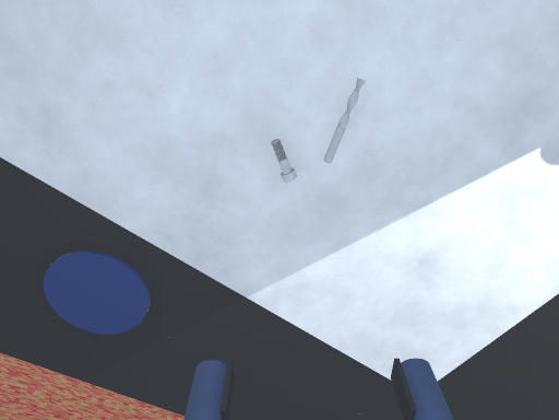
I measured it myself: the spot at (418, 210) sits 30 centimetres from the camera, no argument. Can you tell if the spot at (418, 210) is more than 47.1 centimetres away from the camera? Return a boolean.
False
